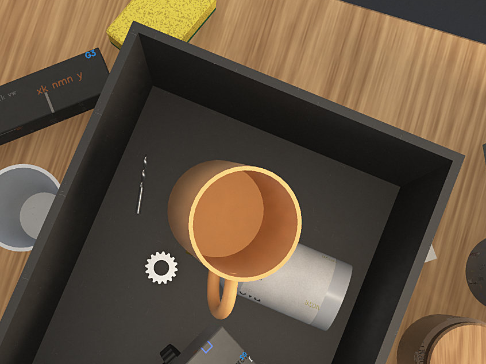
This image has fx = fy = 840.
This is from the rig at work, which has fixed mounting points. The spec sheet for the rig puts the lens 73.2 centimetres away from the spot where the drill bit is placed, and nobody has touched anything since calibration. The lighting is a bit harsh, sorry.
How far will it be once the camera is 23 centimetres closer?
50.2 centimetres
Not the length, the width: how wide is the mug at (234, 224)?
8.2 centimetres
